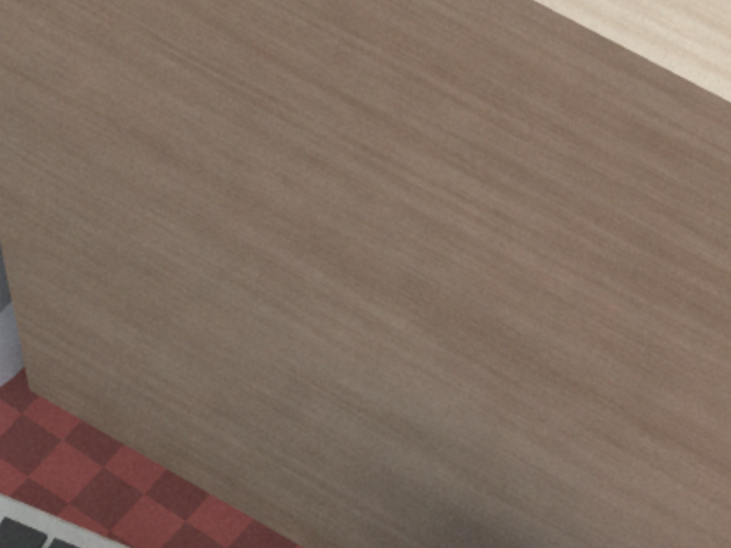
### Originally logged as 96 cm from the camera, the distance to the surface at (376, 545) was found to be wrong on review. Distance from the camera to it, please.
Looks like 153 cm.

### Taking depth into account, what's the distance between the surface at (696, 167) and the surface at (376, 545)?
About 33 cm.

